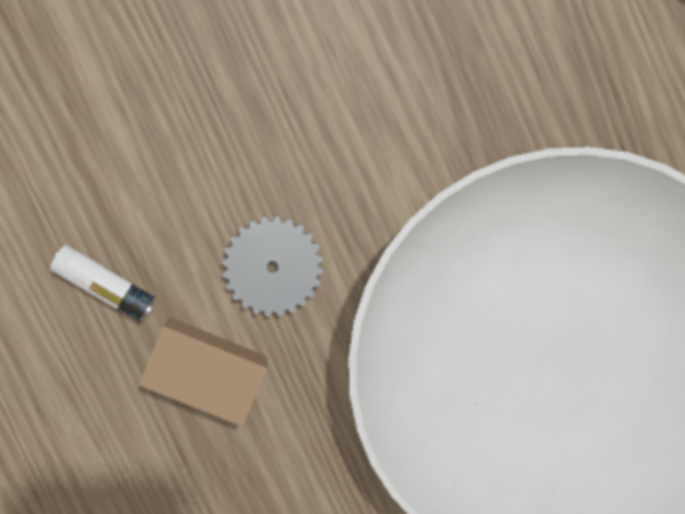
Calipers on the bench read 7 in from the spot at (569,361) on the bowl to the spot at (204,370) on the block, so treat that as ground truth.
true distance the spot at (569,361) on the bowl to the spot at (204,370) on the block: 7 in
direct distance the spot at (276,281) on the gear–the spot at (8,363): 6 in
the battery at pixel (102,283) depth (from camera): 14 in
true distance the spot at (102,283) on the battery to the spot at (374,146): 6 in
